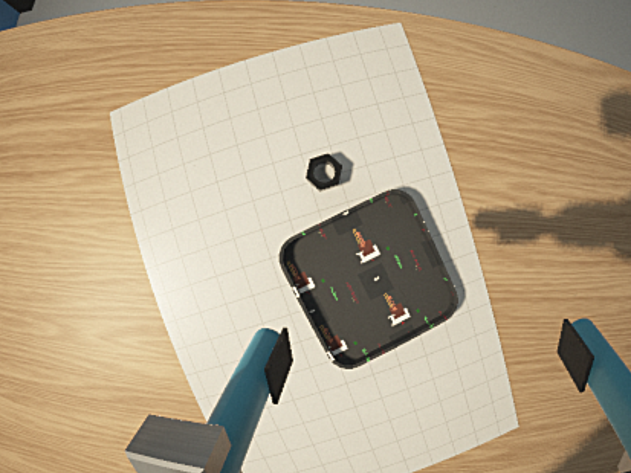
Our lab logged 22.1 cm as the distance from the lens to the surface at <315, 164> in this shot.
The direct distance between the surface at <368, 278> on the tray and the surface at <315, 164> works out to 7.4 cm.
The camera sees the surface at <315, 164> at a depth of 22.1 cm.
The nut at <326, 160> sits 22.1 cm from the camera.
